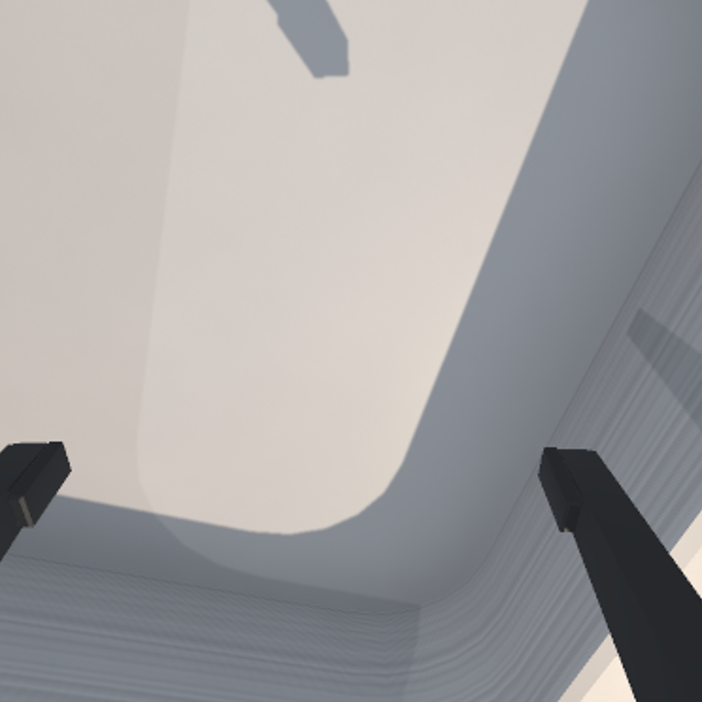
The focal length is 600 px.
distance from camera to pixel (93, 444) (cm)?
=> I'd estimate 20.4 cm.
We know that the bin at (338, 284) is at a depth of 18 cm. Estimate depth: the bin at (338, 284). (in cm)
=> The camera is 18 cm from the bin at (338, 284).
